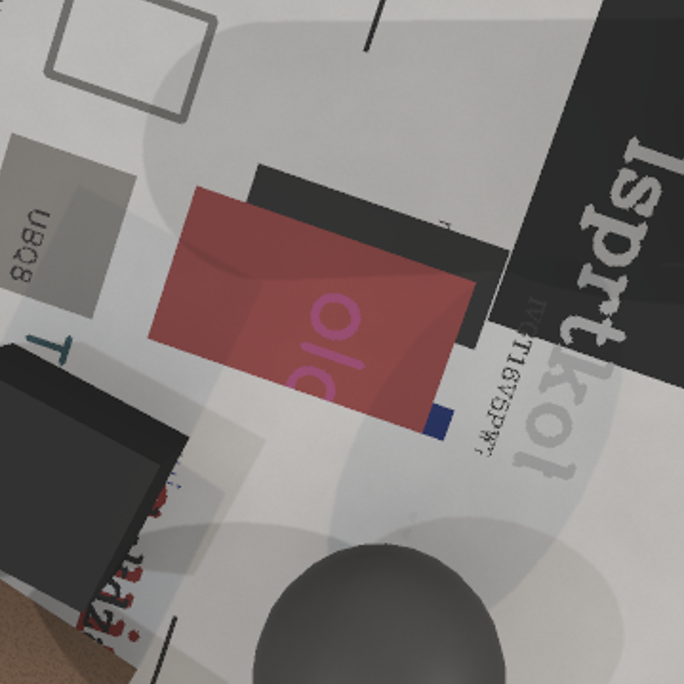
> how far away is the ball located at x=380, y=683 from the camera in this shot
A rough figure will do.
about 0.19 m
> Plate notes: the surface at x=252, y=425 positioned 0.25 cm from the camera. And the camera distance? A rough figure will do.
About 0.25 m, going by the photo. Is 0.25 cm a typo?
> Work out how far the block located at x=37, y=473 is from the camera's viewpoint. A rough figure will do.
about 0.22 m
